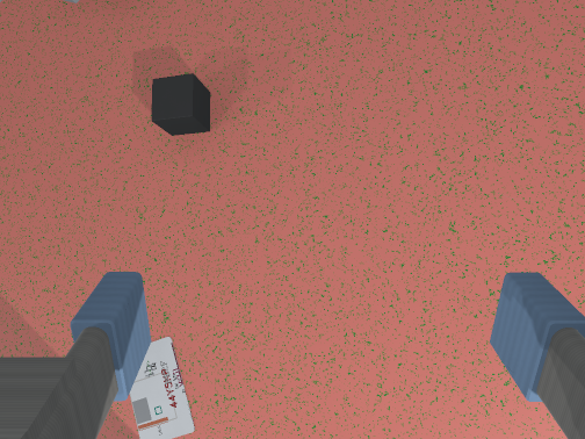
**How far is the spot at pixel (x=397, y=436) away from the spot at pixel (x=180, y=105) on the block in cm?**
33.2

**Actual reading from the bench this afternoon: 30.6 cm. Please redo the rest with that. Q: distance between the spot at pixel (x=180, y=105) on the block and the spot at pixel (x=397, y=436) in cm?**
30.6

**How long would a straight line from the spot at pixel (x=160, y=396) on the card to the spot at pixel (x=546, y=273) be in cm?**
31.4

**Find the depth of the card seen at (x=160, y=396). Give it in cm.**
37.6

